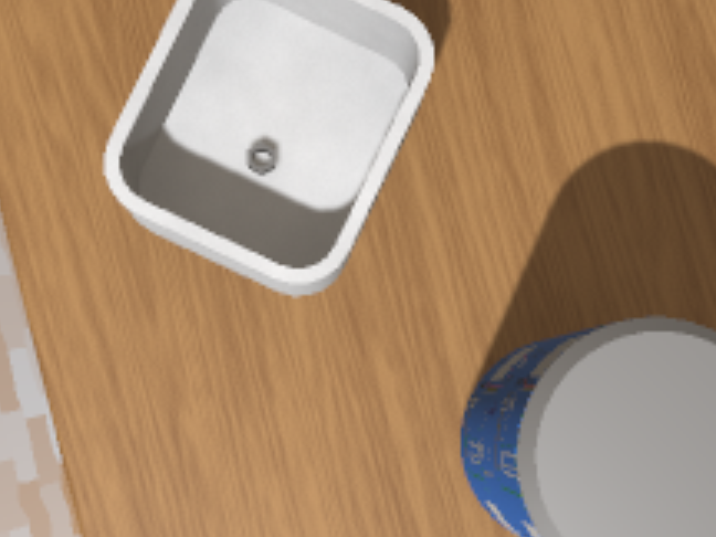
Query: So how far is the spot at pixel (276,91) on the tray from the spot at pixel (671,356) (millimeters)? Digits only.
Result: 180
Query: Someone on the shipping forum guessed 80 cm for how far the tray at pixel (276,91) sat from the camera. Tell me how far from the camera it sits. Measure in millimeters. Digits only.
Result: 386
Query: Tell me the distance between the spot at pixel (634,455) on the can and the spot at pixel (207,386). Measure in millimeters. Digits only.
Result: 164
